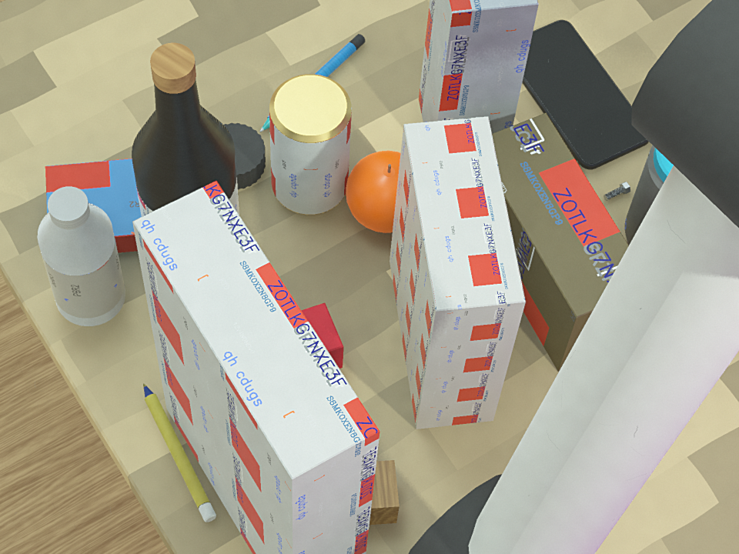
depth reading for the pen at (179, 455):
126.7 cm
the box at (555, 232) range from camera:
127 cm
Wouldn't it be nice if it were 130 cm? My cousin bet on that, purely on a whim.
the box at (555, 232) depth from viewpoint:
127 cm
